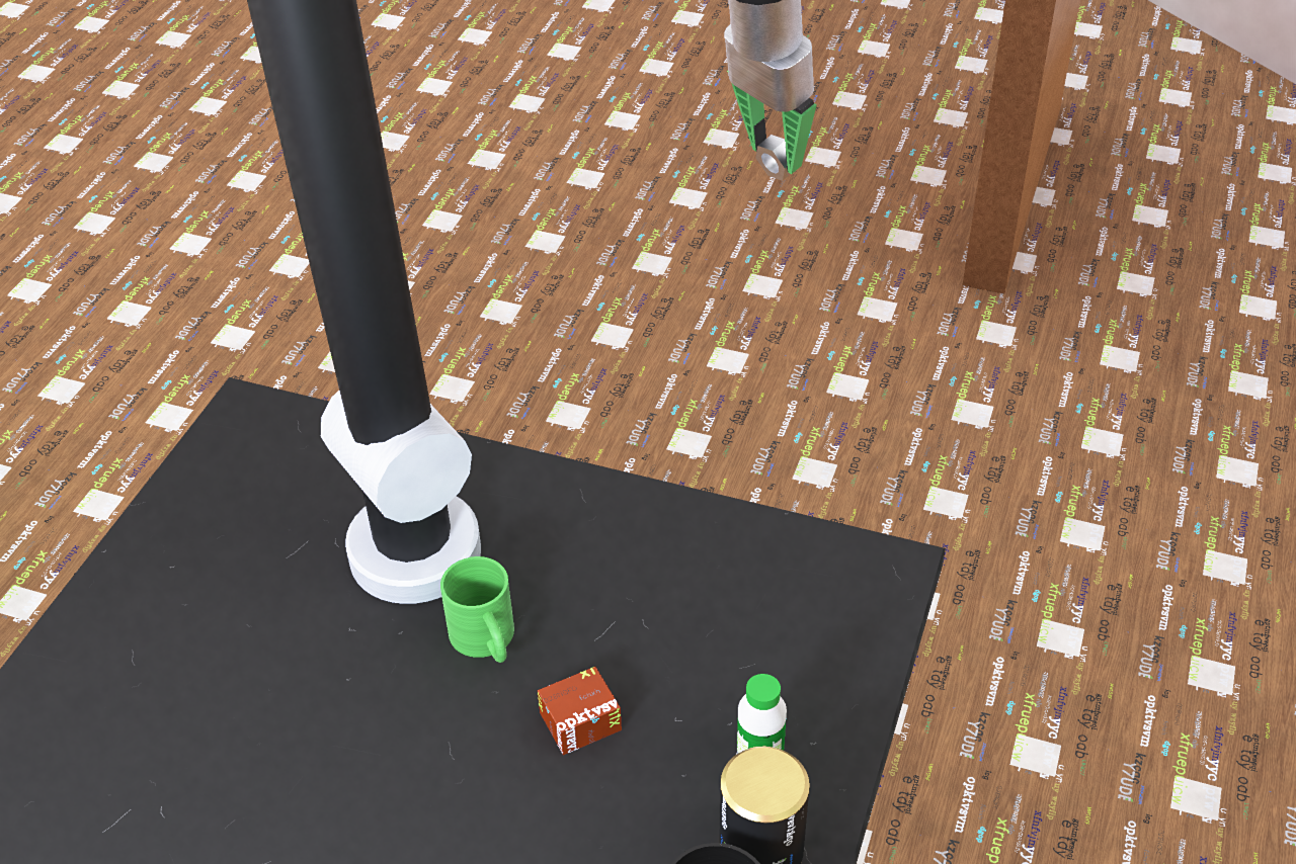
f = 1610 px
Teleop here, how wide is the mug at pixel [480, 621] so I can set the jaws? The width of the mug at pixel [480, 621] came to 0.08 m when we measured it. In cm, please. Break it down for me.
Real size = 8.0 cm (your figure)
Answer: 8.0 cm
